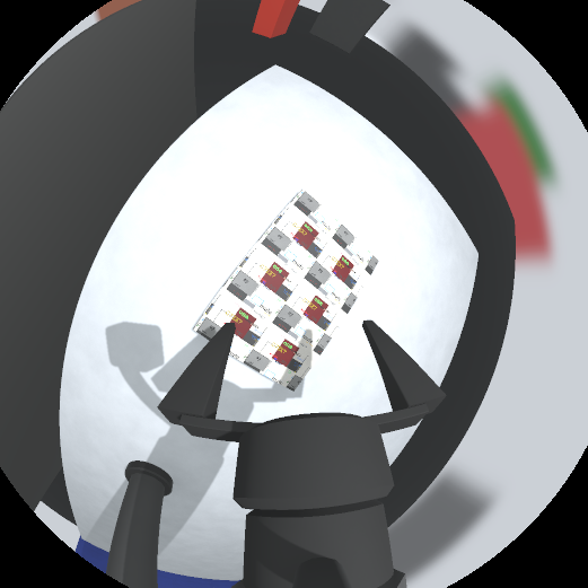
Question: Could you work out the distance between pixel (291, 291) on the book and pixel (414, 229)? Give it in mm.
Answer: 283

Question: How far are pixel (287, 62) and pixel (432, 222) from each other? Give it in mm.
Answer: 2070

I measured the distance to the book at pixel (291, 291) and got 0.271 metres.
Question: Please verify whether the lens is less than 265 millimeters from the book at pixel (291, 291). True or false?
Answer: false

